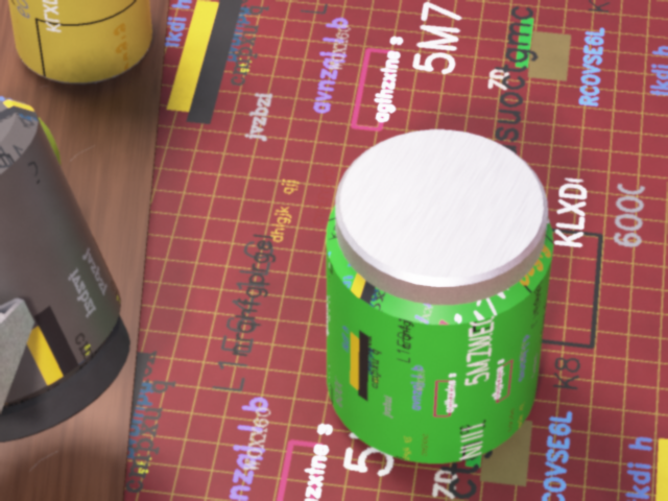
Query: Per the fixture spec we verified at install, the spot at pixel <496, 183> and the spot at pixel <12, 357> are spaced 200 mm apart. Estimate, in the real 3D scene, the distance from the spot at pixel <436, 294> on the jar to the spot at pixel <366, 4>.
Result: 304 mm
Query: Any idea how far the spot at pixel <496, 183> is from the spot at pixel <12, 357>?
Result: 200 mm
